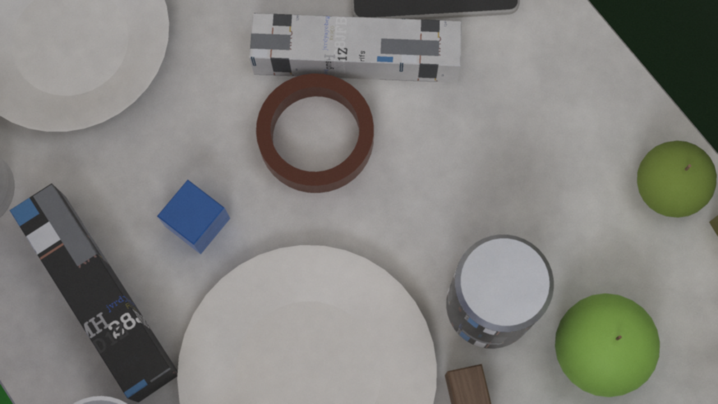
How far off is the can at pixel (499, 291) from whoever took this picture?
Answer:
Roughly 82 centimeters
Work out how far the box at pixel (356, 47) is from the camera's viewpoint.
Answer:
Roughly 94.4 centimeters
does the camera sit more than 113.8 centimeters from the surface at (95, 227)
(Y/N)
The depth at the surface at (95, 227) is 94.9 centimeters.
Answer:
N
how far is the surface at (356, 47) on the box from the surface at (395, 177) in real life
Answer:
Roughly 11.7 centimeters
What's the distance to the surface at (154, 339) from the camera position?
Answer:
Roughly 90.1 centimeters
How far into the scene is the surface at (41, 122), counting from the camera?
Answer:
Roughly 95.1 centimeters
